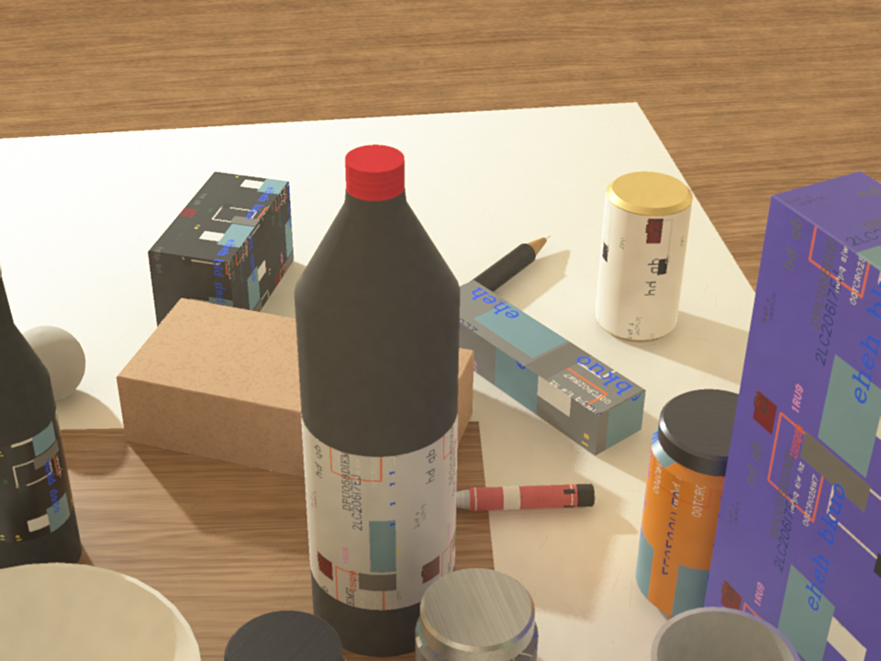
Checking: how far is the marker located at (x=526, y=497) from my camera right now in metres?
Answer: 0.929
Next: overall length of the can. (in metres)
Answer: 0.133
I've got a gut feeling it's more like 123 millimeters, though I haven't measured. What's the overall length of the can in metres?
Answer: 0.133
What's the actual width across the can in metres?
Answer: 0.064
